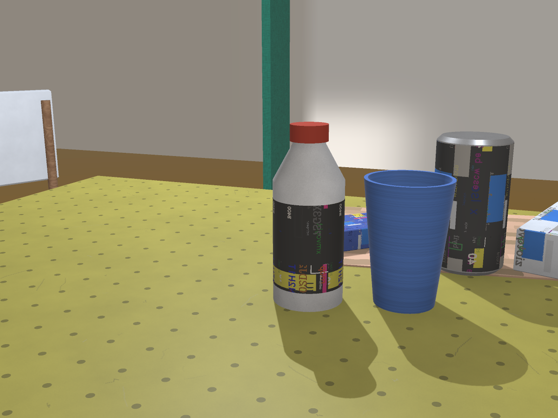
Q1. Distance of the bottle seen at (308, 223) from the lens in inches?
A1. 18.4

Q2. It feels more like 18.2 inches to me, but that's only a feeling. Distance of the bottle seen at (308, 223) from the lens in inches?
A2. 18.4

